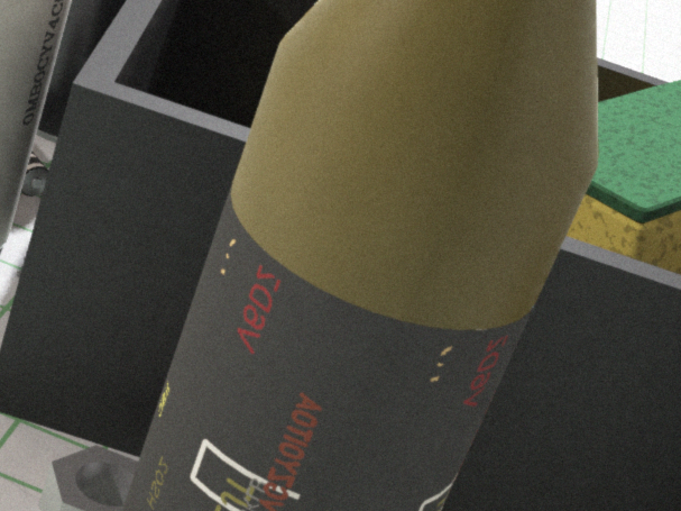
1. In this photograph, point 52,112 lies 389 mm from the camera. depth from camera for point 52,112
389 mm
